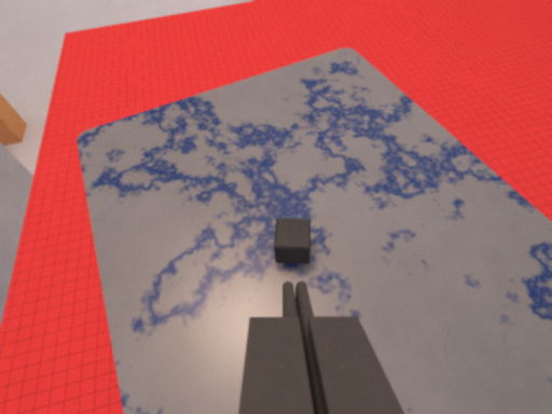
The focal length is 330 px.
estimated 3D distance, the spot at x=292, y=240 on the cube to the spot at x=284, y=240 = 0.007 m
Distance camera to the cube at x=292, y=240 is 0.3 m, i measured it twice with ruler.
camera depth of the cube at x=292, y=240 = 0.3 m
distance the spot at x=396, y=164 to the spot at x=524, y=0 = 0.48 m
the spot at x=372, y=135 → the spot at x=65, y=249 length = 0.371 m
